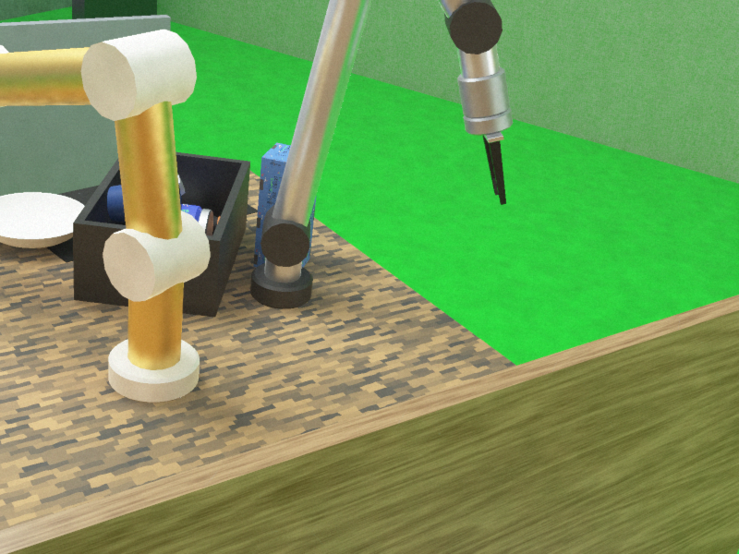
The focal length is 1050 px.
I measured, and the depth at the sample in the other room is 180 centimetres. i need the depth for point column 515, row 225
Roughly 363.2 centimetres.
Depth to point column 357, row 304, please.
Roughly 156.4 centimetres.
